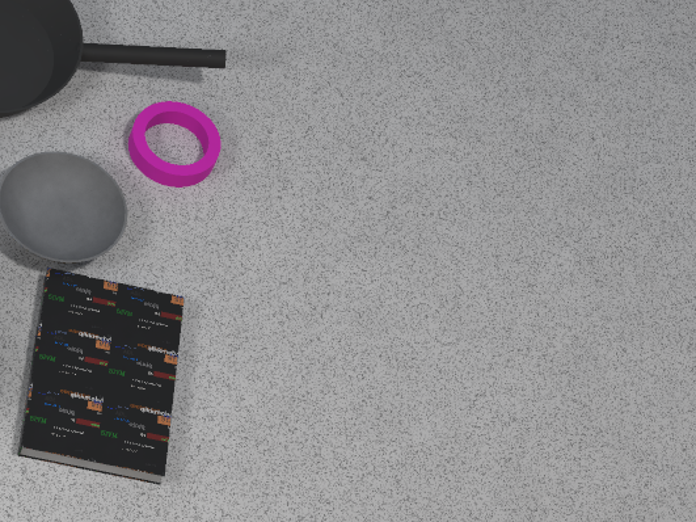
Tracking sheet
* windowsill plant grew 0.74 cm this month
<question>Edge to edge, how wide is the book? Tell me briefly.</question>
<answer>15 cm wide.</answer>
